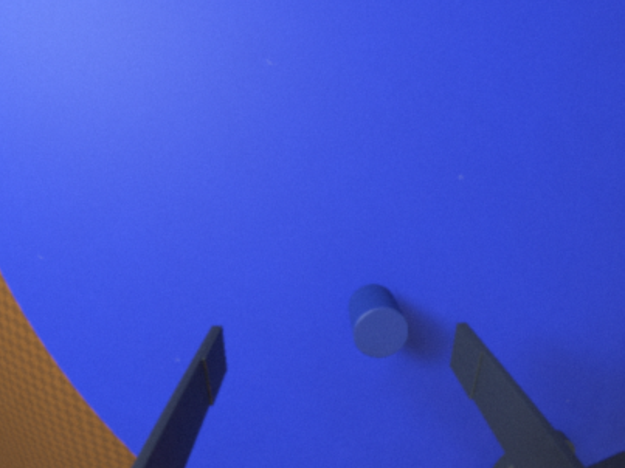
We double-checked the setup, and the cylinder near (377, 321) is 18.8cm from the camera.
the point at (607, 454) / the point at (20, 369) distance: 201.3cm
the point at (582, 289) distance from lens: 22.6cm
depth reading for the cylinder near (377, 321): 18.8cm
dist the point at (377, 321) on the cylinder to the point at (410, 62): 15.8cm
